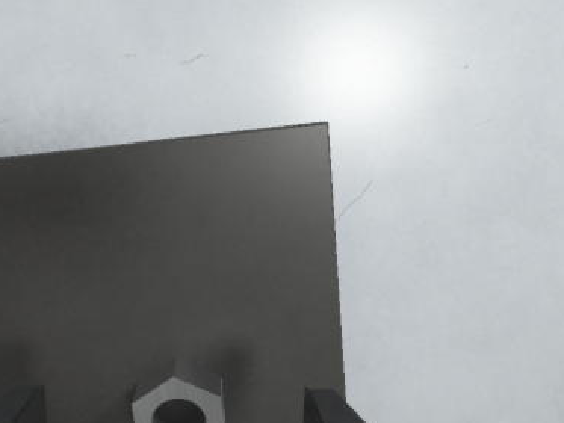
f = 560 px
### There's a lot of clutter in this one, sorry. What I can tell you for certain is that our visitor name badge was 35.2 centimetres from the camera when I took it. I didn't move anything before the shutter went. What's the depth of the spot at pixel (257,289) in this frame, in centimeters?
20.6

